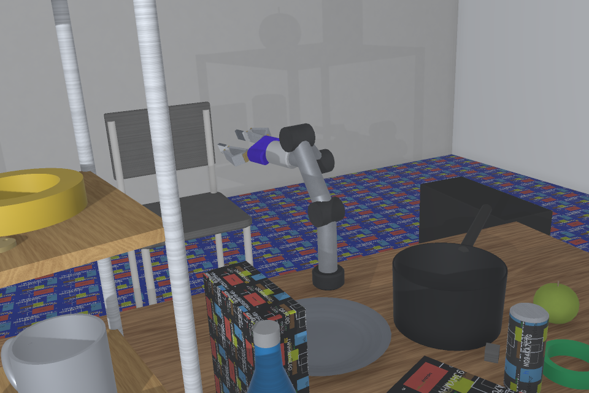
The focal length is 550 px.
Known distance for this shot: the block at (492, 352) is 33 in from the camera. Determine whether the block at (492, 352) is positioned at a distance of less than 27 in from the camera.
no
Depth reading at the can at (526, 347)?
approx. 29.1 in
